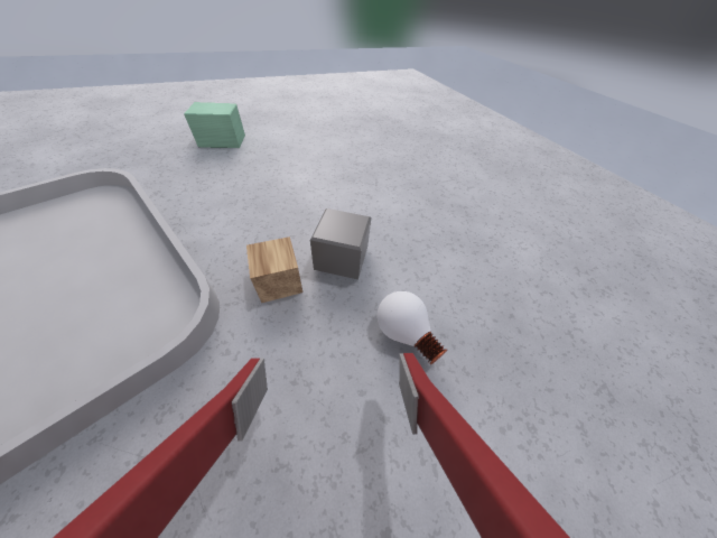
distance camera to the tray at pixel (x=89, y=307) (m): 0.141
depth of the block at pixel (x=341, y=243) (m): 0.145
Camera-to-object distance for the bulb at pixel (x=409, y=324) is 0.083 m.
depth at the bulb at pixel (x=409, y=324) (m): 0.083
